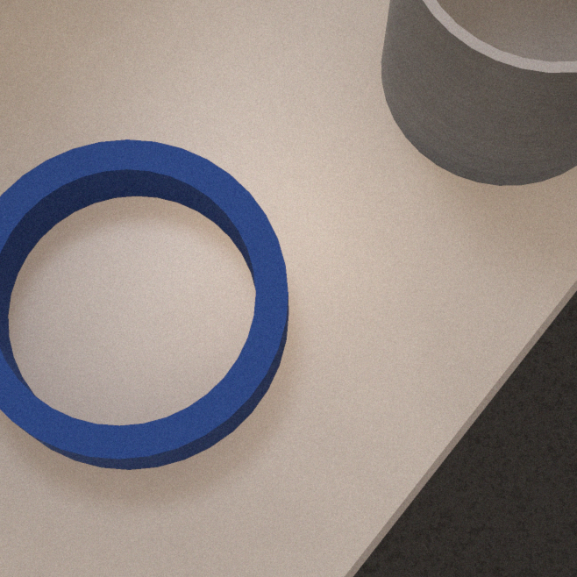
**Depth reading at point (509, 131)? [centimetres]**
about 36.8 cm

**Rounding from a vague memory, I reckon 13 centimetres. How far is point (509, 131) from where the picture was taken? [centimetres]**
about 36.8 cm

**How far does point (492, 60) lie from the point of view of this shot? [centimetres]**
about 33.1 cm

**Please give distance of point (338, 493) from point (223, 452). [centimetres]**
about 3.6 cm

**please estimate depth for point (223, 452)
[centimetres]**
about 38.9 cm

